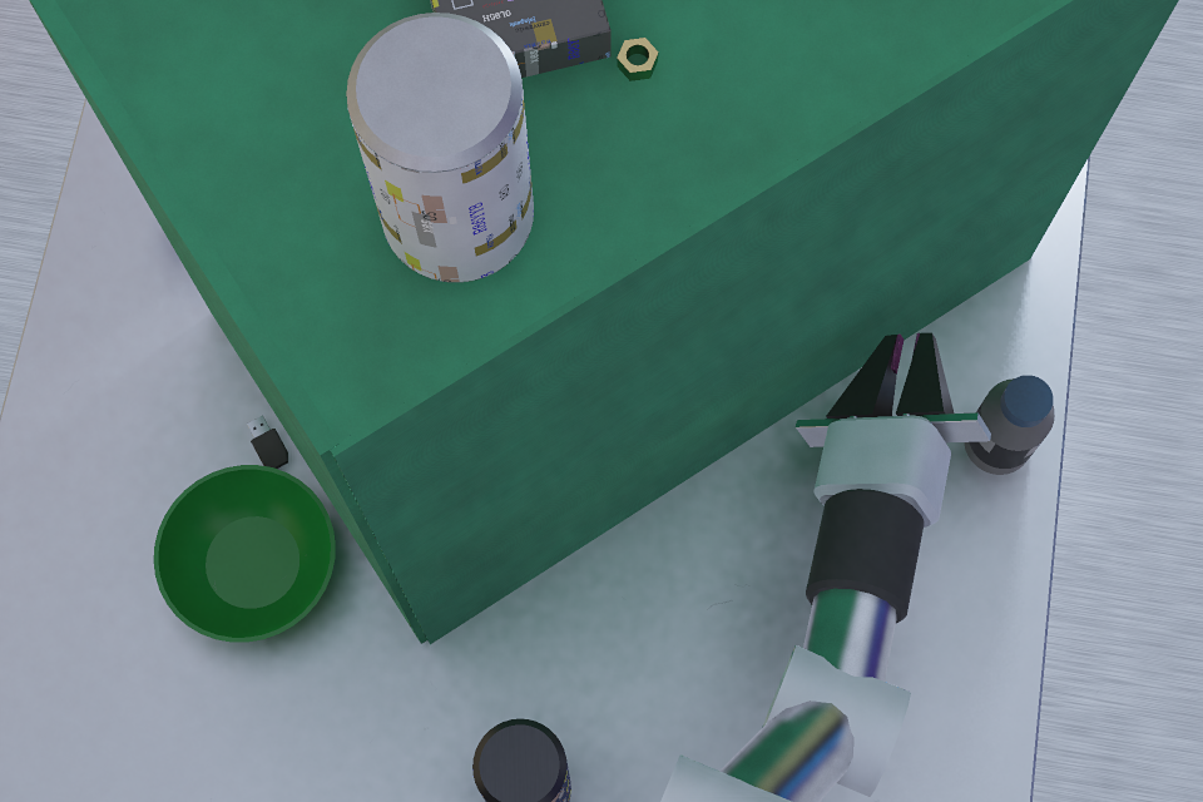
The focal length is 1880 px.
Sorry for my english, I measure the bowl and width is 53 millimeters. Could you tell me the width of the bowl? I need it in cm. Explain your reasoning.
Real span ≈ 5.3 cm (your figure)
Answer: 5.3 cm
